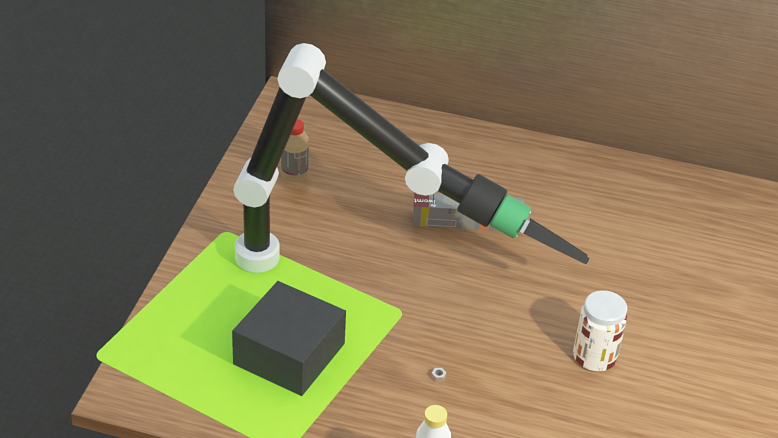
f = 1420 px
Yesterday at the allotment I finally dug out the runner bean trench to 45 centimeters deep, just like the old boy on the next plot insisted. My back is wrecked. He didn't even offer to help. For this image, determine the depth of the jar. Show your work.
True span ≈ 12.7 cm
Edges: (592, 370), (608, 291)
Span in the image = √((608 - 592)² + (370 - 291)²) = 81 px
Depth = focal length × true span / span in the image = 1420 × 12.7 / 81 = 222.6 cm
